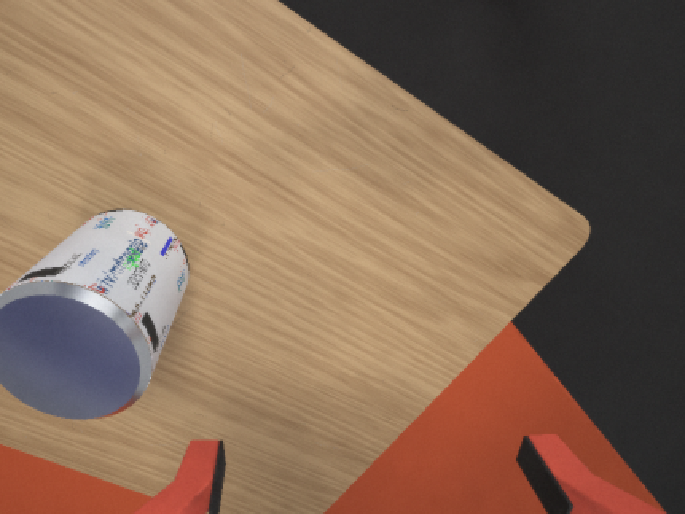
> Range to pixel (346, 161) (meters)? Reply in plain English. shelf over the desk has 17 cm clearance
I'd say 0.27 m.
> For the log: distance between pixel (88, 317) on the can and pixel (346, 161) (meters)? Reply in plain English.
Somewhere around 0.167 m.
